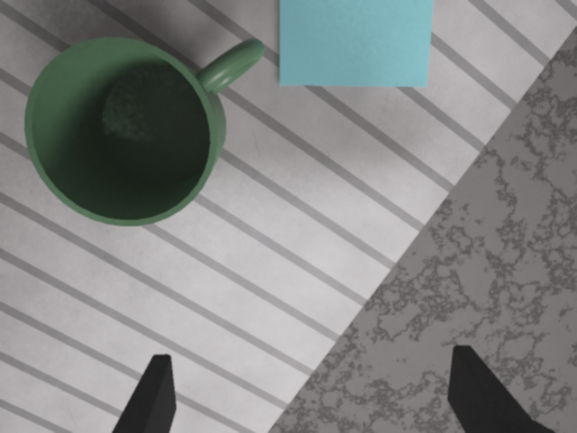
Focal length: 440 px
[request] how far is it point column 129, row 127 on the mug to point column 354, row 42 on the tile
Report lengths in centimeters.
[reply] About 15.5 cm, straight-line.
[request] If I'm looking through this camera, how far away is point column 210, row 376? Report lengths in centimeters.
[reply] Depth: 33.9 cm.
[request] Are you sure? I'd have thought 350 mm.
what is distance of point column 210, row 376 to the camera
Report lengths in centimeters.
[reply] Its depth is about 33.9 cm.
